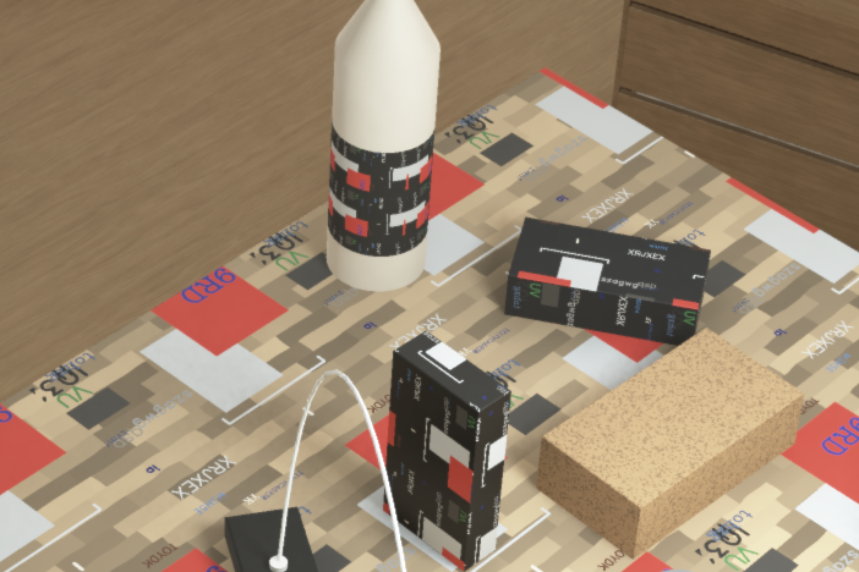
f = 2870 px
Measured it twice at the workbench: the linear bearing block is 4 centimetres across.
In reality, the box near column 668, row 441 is 12 centimetres wide.
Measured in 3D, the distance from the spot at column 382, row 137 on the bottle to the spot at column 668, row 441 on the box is 36 centimetres.
